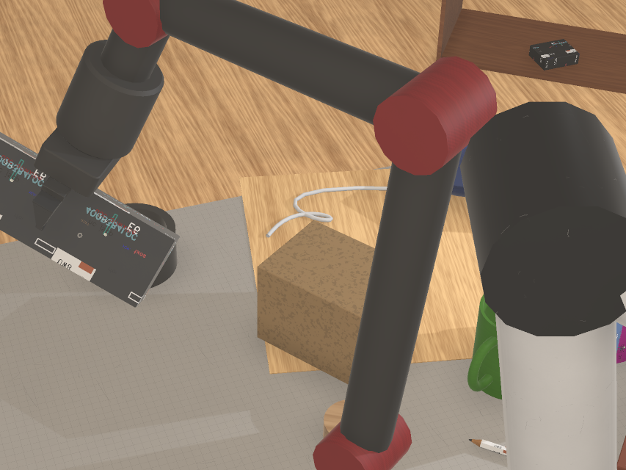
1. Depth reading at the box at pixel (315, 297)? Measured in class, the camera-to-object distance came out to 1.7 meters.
1.7 meters.
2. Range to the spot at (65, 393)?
About 1.727 meters.
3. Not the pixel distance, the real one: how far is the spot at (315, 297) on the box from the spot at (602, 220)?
About 0.852 meters.
